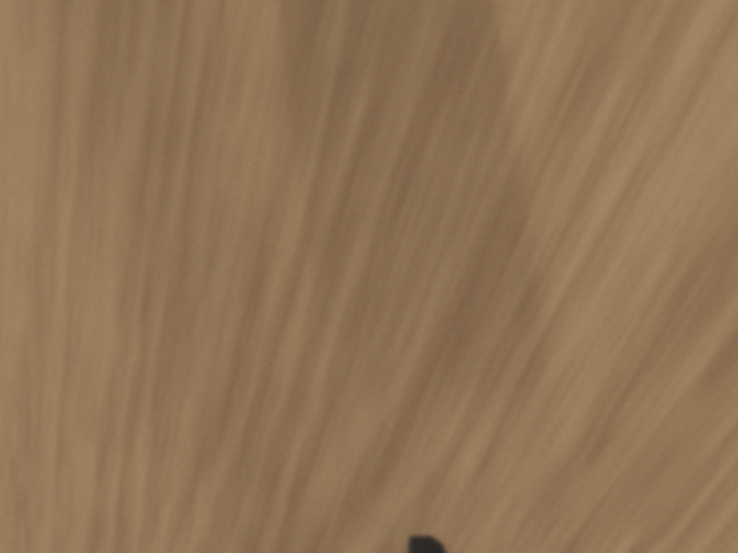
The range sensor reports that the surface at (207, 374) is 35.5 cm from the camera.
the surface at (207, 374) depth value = 35.5 cm.
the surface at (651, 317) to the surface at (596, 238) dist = 3.5 cm.
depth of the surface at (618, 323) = 30.8 cm.
